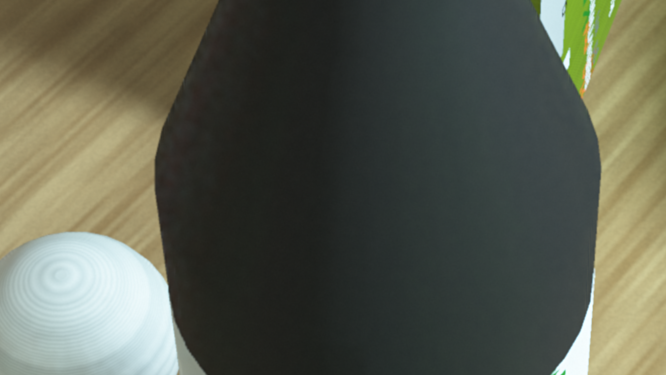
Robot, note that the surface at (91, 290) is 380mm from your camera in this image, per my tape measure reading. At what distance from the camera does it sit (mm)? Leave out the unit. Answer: 380
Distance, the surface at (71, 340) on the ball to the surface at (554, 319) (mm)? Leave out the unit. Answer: 112
